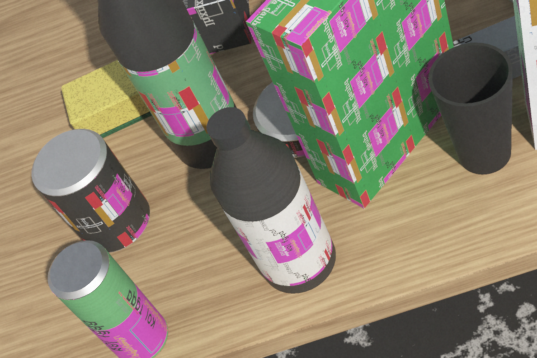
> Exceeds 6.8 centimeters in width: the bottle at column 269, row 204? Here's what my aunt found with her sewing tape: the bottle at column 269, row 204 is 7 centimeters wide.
Yep
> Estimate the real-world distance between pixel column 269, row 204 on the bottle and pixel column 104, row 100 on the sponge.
About 34.1 centimeters
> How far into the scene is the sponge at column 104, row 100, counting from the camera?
About 101.2 centimeters
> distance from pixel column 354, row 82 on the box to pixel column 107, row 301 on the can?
About 27.4 centimeters
